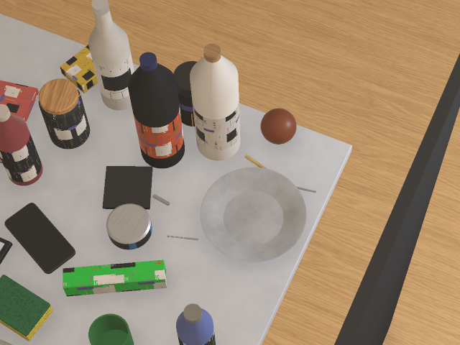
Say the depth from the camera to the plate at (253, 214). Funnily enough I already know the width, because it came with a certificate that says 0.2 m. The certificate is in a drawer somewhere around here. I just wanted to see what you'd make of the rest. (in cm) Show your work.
True span = 20.0 cm (your figure)
Edges: (200, 218), (306, 210)
Span in the image = √((306 − 200)² + (218 − 210)²) = 106 px
Focal length ≈ 1010 px
Distance from the camera = focal length × true span ÷ span in the image = 1010 × 20.0 ÷ 106 = 190.6 cm
